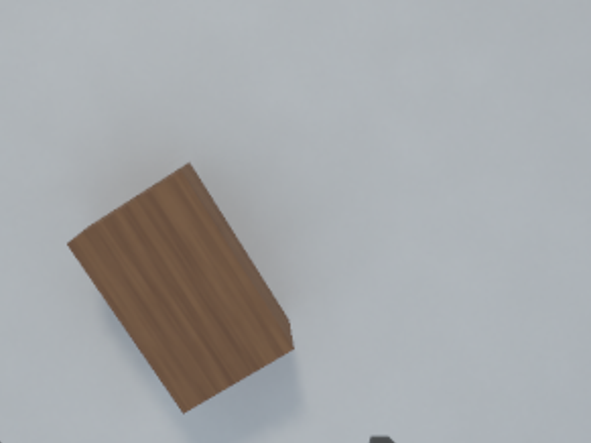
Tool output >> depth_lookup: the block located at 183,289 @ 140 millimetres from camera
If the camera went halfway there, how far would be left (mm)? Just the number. 70
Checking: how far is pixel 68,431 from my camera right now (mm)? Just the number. 163
